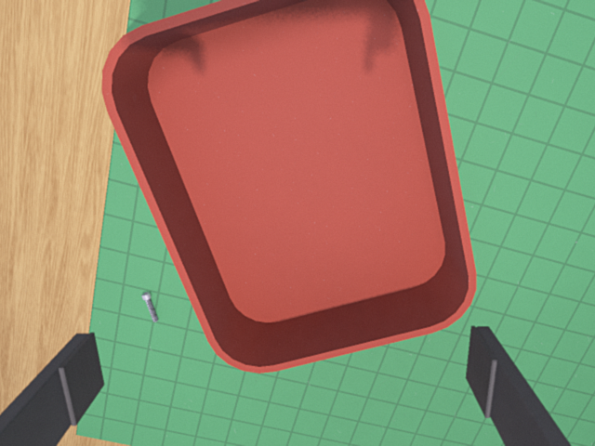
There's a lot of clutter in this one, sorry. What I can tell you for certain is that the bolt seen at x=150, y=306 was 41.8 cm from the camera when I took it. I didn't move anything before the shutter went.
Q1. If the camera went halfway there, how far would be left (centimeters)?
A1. 20.9

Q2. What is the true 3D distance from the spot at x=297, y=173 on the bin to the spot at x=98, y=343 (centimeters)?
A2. 26

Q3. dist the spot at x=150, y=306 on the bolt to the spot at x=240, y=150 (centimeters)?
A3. 17

